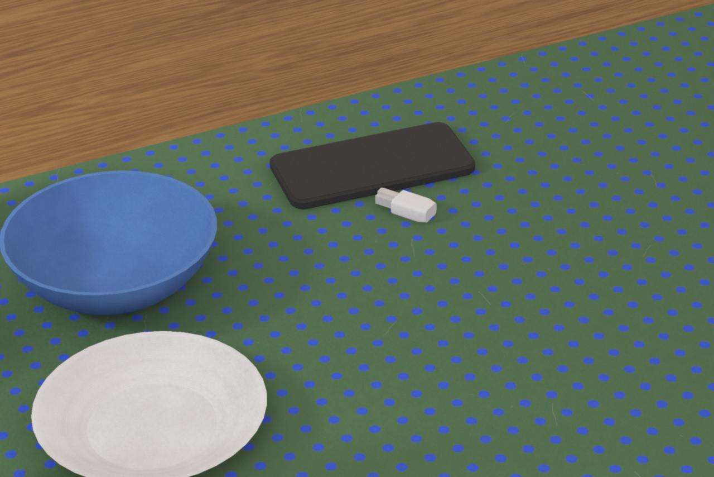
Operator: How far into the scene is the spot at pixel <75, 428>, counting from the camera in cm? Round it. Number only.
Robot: 109
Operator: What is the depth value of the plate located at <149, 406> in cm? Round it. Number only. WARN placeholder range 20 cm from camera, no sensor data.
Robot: 111
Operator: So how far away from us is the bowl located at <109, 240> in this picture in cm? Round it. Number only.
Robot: 125
